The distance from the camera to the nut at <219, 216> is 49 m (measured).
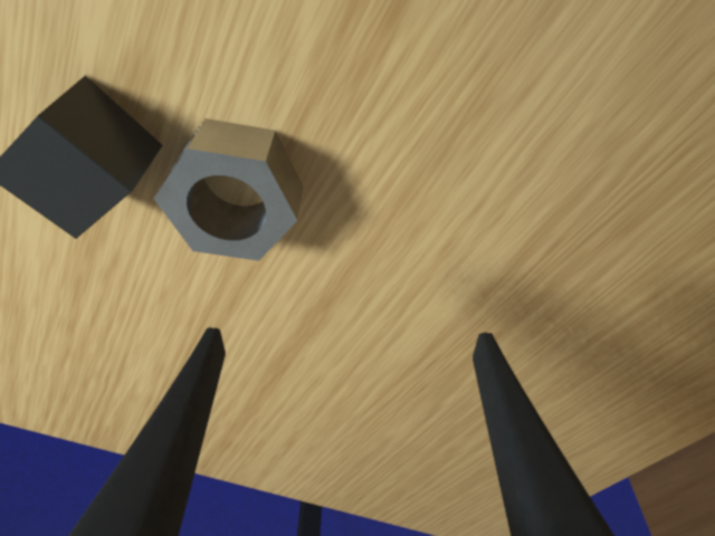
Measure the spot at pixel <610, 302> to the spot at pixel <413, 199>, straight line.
~0.1 m

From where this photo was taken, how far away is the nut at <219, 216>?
Roughly 0.17 m. The 49 m figure must have the wrong number or unit.

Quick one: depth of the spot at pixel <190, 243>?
~0.17 m

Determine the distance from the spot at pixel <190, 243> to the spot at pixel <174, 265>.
~0.04 m

